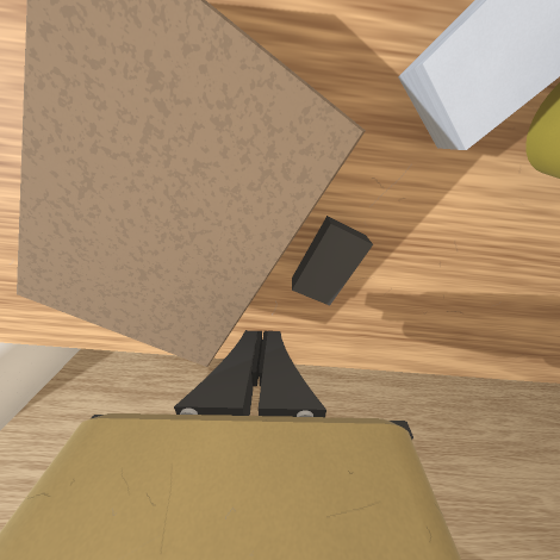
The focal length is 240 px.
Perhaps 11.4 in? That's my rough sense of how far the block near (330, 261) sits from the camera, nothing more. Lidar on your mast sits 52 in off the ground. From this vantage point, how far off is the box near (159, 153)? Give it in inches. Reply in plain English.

The camera sees the box near (159, 153) at a depth of 3.1 in.

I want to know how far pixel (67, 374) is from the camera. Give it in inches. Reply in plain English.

The range from the camera to pixel (67, 374) is 21.1 in.

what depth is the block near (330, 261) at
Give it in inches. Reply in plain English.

The depth of the block near (330, 261) is 5.7 in.

